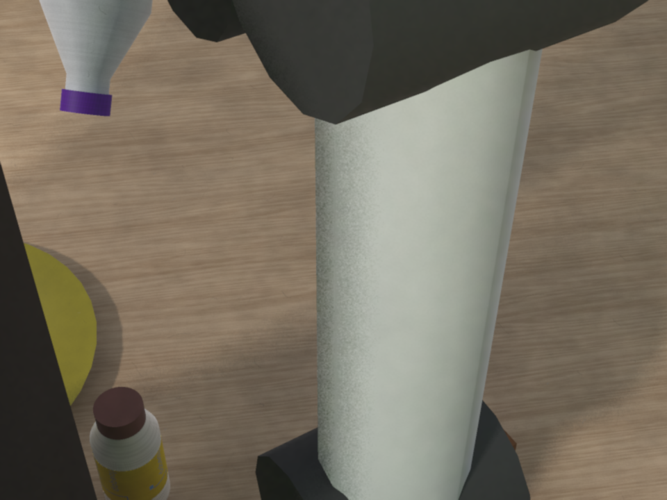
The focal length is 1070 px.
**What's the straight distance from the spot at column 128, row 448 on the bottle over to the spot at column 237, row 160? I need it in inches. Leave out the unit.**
14.2

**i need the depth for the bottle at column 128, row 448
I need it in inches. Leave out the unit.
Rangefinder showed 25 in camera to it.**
25

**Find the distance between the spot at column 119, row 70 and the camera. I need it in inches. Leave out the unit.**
40.3

